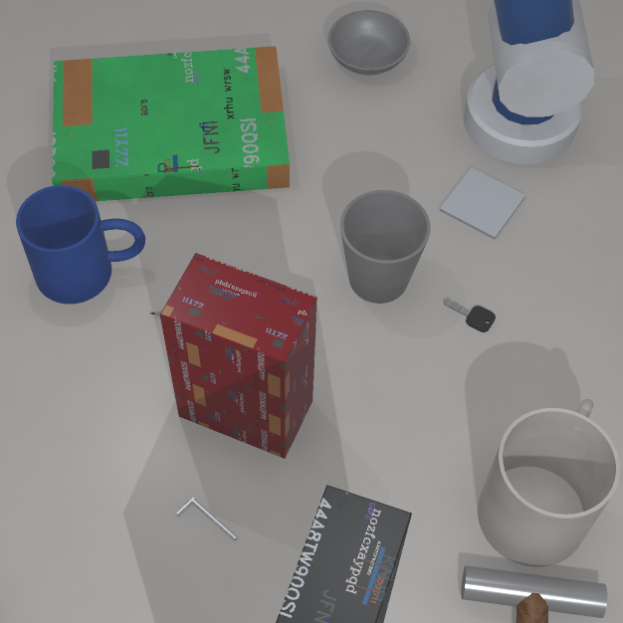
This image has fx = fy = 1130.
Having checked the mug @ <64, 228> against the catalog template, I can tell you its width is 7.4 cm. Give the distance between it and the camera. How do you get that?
True size = 7.4 cm (as stated)
Edge pixels: (27, 198), (109, 278)
Size in the image = √((109 - 27)² + (278 - 198)²) = 115 px
Depth = focal length · true size / size in the image = 1130 · 7.4 / 115 = 72.7 cm
